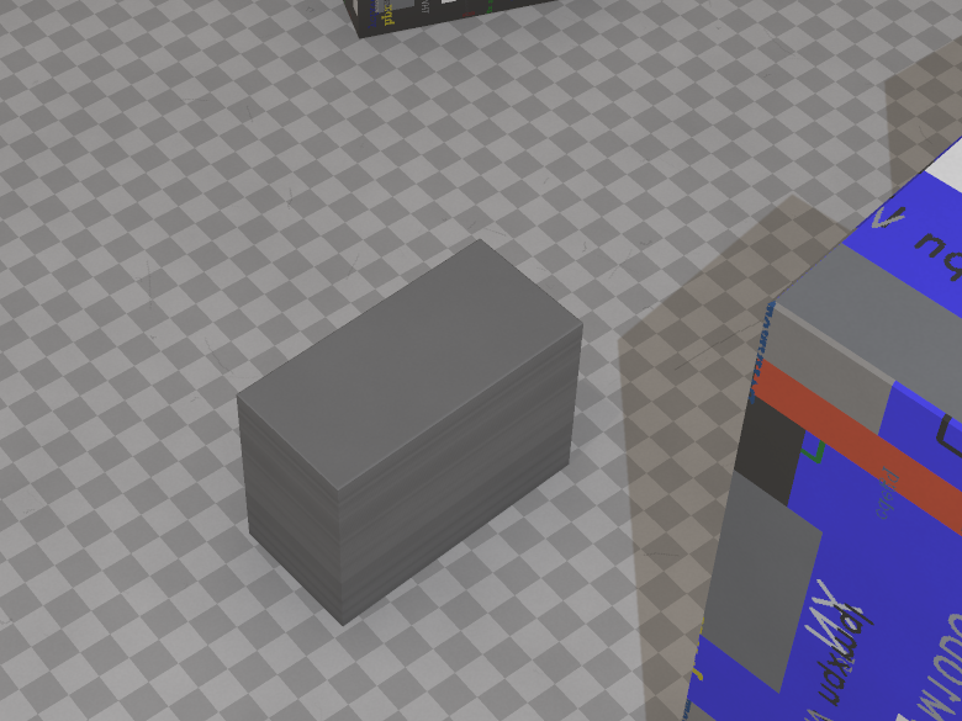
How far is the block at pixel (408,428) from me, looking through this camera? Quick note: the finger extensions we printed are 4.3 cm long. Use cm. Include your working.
True size ≈ 10.6 cm
Endpoints: (253, 536), (567, 311)
Apparent size = √((567 − 253)² + (536 − 311)²) = 386 px
Focal length ≈ 2110 px
Distance from the camera = focal length × true size / apparent size = 2110 × 10.6 / 386 = 57.9 cm
